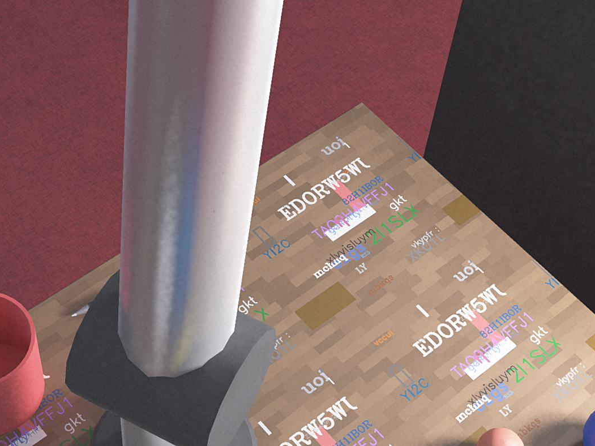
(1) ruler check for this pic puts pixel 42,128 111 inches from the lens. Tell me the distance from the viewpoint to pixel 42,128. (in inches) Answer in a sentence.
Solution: No need to estimate: it's 111 inches.
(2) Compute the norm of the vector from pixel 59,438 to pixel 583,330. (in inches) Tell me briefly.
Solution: 25.1 inches
